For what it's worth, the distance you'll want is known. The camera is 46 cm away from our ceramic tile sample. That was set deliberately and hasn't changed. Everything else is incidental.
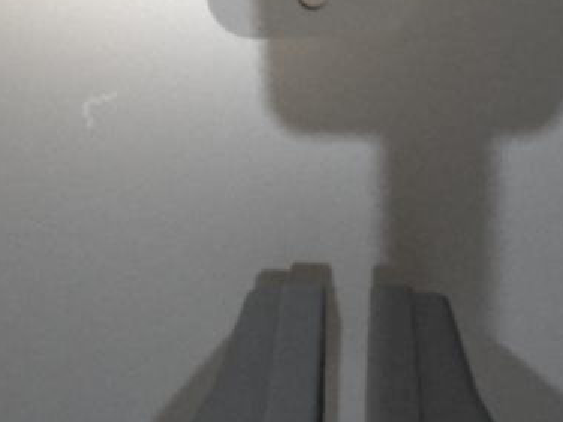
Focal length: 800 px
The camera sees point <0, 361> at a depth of 13 cm.
